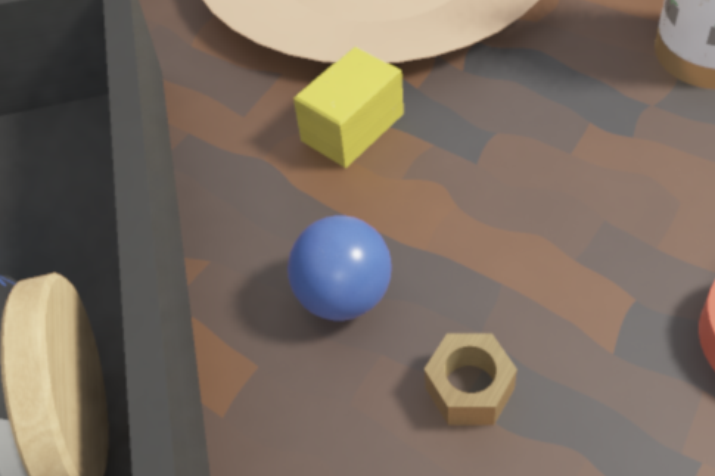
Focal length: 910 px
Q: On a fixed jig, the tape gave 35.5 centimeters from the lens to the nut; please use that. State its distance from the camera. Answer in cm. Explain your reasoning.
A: Distance ≈ 35.5 cm (your figure)
So the depth is 35.5 cm.
